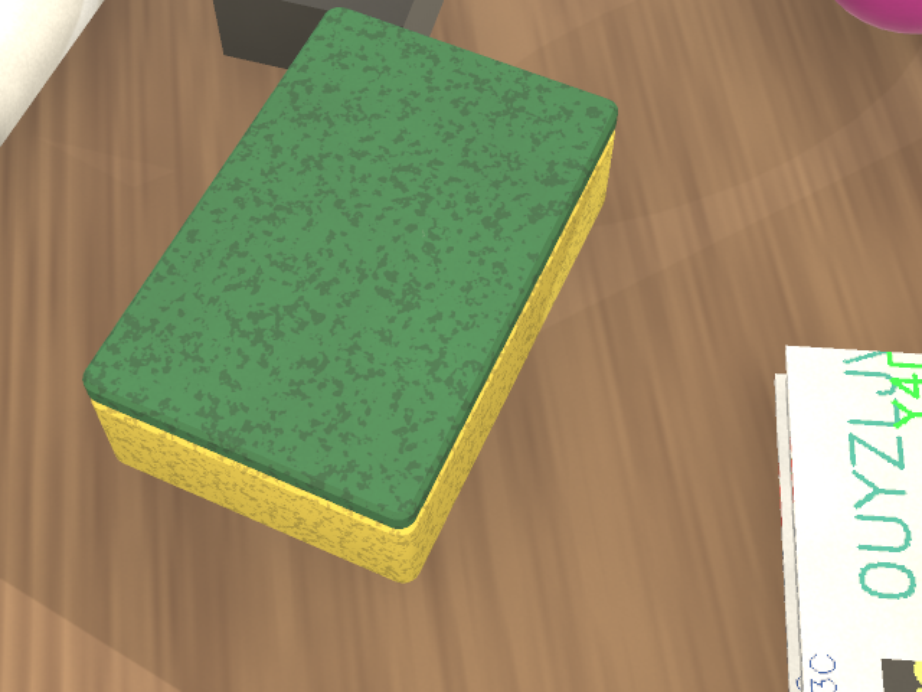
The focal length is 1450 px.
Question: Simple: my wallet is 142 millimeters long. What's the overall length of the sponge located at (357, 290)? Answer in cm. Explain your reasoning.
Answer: Depth ≈ 29.2 cm
Endpoints: (233, 509), (461, 50)
Size in the image = √((461 − 233)² + (509 − 50)²) = 513 px
True size = depth × size in the image ÷ focal length = 29.2 × 513 ÷ 1450 = 10.3 cm
